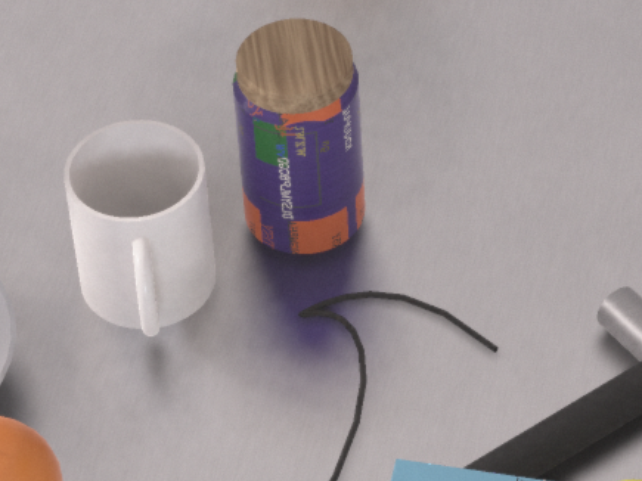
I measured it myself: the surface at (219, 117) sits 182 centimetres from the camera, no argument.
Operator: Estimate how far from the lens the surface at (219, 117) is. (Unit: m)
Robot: It's 1.82 meters.
